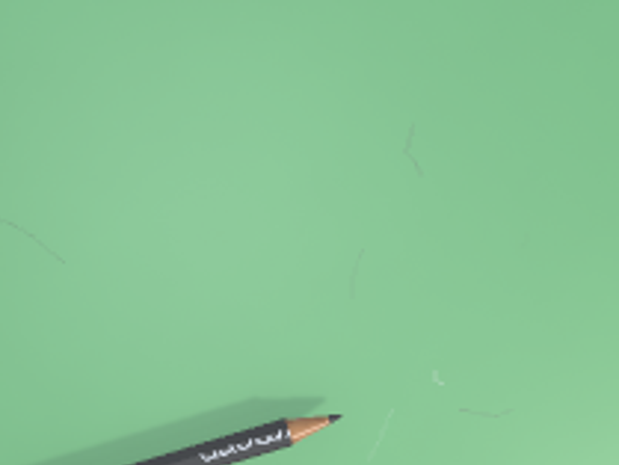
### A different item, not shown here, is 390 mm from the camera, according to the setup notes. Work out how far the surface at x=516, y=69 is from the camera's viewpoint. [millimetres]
roughly 283 mm

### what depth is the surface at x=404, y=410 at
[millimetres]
roughly 290 mm

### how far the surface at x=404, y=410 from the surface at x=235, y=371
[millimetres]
roughly 50 mm

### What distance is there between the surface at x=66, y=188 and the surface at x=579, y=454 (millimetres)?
roughly 165 mm

